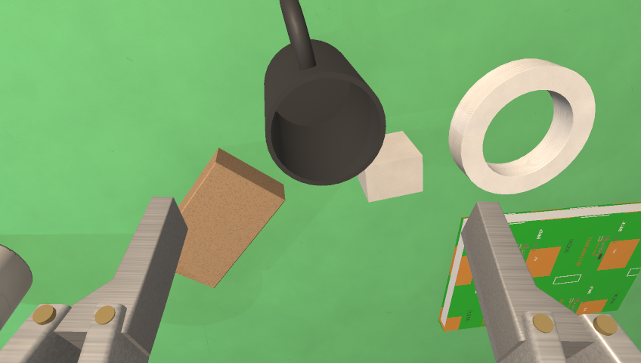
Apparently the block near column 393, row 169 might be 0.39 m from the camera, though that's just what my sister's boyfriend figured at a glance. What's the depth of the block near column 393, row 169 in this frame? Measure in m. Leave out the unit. 0.282
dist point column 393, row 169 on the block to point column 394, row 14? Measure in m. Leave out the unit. 0.11
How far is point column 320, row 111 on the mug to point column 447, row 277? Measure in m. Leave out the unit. 0.243
